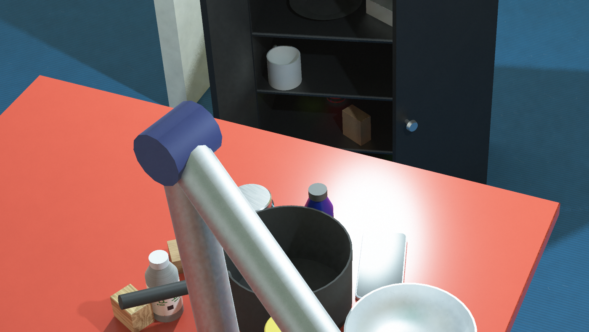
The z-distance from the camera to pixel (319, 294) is 1.82 m.
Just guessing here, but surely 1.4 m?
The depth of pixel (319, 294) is 1.82 m.
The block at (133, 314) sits 1.9 m from the camera.
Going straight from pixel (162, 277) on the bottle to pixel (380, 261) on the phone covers 0.36 m.
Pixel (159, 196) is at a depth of 2.17 m.
